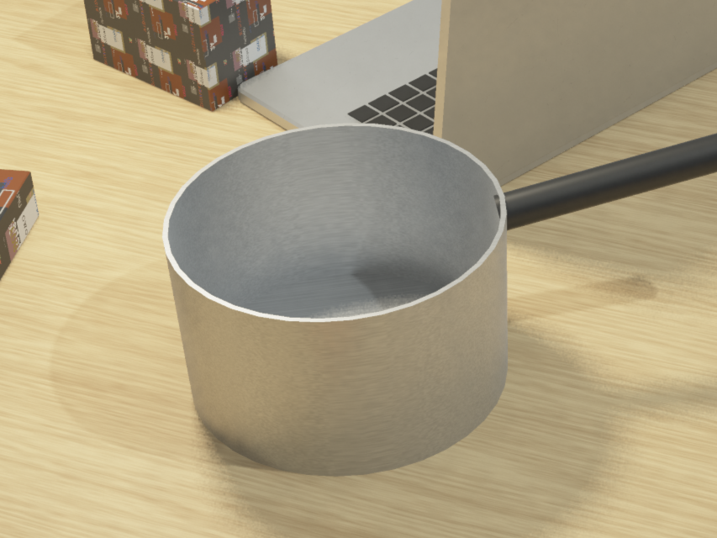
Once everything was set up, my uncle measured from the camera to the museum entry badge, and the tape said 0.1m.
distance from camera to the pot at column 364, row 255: 1.41m
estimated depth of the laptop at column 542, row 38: 1.43m
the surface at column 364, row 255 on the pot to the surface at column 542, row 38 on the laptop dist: 0.18m
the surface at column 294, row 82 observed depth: 1.6m
